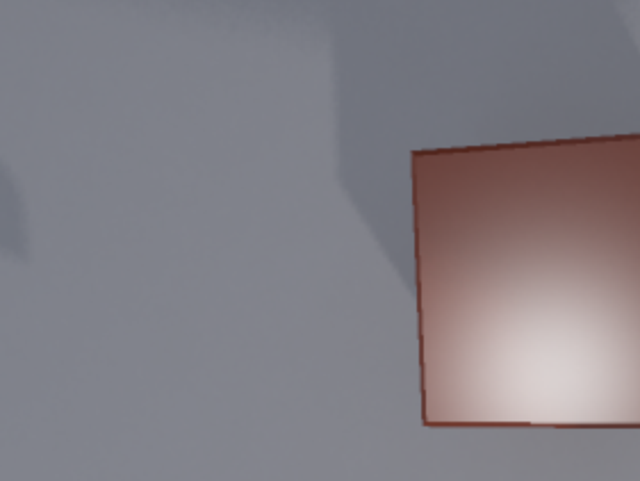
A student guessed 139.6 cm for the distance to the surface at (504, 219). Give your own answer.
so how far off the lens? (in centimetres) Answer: The depth is 14.8 cm.
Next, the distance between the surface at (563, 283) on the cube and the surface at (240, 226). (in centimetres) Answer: approx 8.4 cm
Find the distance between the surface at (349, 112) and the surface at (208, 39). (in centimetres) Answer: approx 3.5 cm
